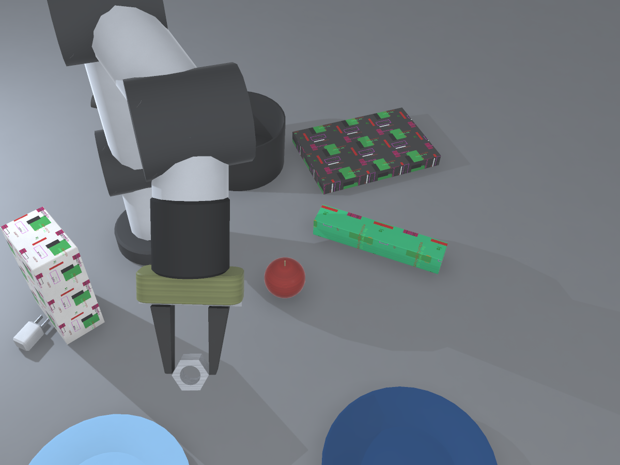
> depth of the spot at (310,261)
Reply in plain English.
In camera coordinates, the spot at (310,261) has a depth of 1.003 meters.
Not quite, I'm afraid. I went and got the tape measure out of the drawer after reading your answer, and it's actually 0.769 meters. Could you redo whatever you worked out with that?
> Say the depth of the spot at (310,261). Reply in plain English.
Along the camera's viewing axis, the spot at (310,261) is 0.769 meters out.
